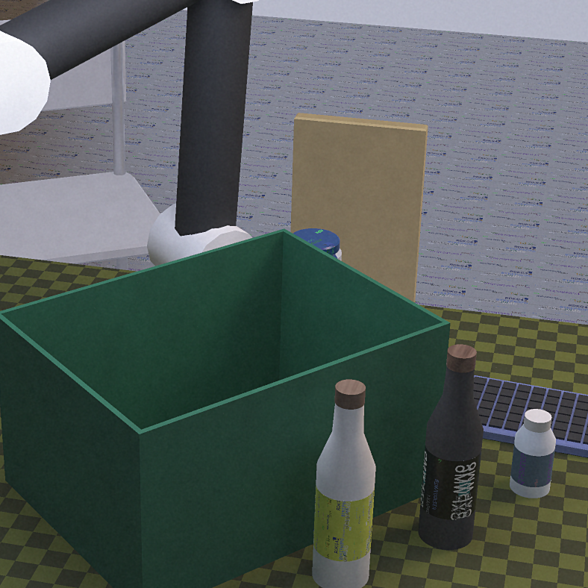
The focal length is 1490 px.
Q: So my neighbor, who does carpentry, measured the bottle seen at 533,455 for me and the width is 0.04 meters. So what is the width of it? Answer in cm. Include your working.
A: True span ≈ 4.0 cm (from the question)
No estimate is needed, so the answer is 4.0 cm.
